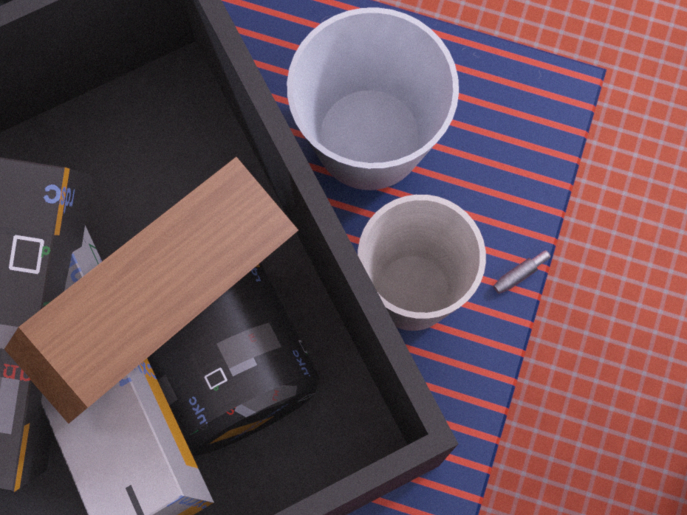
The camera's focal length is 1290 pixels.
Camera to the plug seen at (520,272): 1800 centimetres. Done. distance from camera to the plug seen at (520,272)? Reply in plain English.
I think there's been a mix-up: it looks like 73 centimetres, not 1800 centimetres.
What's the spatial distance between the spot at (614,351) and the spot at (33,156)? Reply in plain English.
Looks like 85 centimetres.
